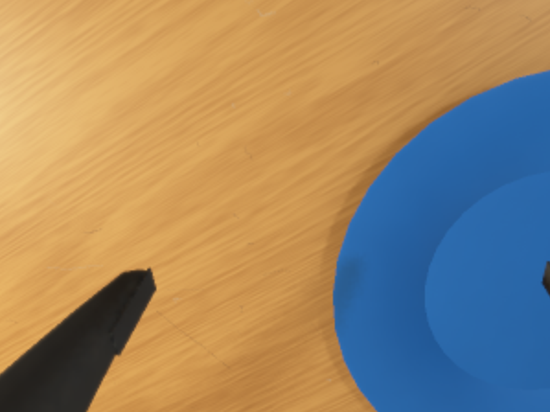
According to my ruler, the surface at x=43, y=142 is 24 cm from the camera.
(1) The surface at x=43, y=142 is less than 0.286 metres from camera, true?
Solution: Yes.
